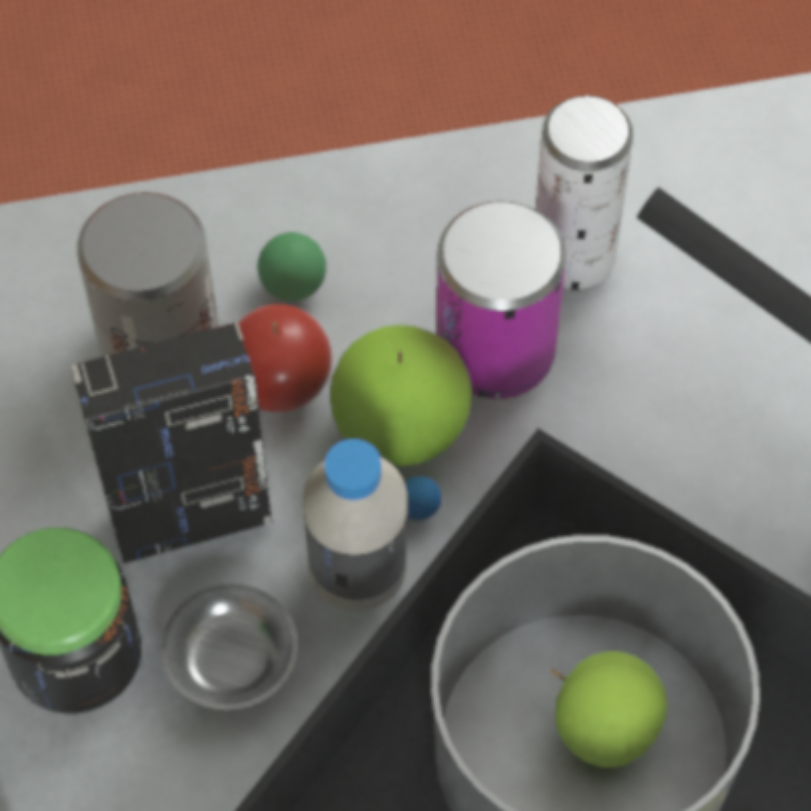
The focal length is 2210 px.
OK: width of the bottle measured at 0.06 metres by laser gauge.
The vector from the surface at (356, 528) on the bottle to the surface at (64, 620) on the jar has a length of 0.175 metres.
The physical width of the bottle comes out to 0.06 metres.
